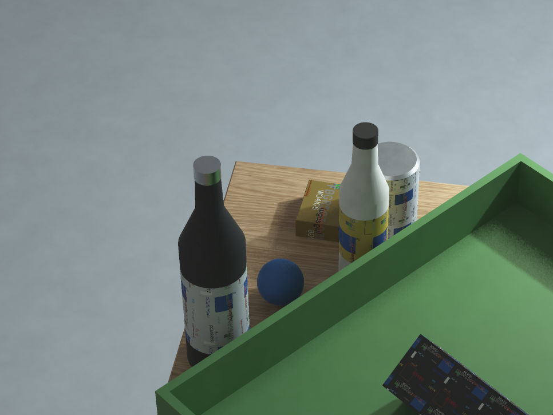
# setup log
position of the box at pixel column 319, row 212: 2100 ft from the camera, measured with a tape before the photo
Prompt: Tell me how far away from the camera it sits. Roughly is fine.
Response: It looks closer to 7 ft, so I'd double-check that 2100 ft.

